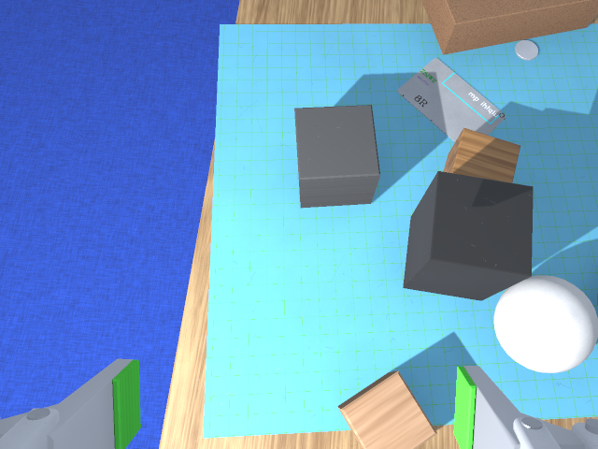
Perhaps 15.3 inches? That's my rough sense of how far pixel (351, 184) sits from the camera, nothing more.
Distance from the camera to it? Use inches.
13.5
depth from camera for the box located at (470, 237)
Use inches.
11
